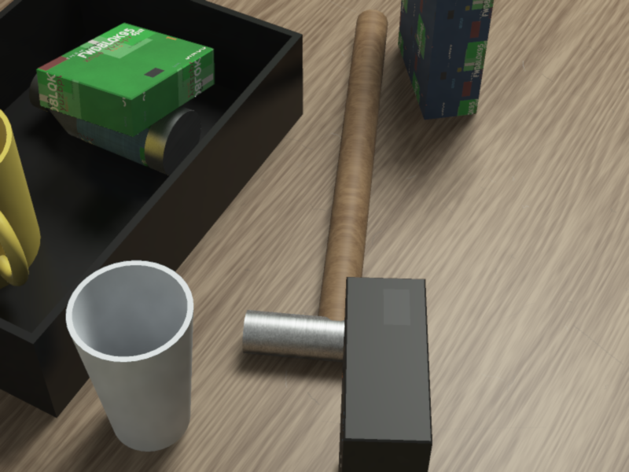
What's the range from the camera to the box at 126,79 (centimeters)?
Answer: 71.8cm.
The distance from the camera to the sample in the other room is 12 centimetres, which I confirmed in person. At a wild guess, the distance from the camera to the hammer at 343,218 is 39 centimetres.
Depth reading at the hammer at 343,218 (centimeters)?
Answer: 72.6cm.
